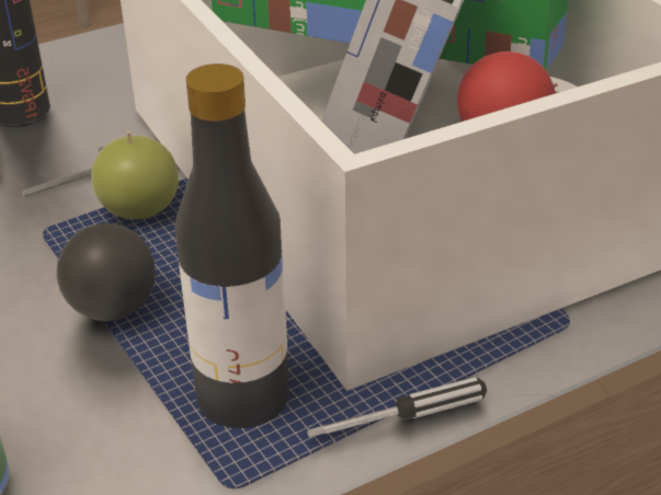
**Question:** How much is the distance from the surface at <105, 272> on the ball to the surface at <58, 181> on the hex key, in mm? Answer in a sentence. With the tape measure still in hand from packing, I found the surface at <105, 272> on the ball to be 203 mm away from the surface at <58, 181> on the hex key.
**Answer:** A string stretched from the surface at <105, 272> on the ball to the surface at <58, 181> on the hex key would measure 203 mm.

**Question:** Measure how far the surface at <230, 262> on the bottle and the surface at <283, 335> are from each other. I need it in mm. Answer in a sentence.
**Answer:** Measured point to point, the surface at <230, 262> on the bottle and the surface at <283, 335> are 81 mm apart.

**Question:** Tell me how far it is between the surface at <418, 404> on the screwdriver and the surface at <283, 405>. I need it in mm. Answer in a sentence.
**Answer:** A straight line from the surface at <418, 404> on the screwdriver to the surface at <283, 405> would be 85 mm long.

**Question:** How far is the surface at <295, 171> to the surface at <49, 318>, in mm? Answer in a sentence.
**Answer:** Taking depth into account, the surface at <295, 171> and the surface at <49, 318> are 223 mm apart.

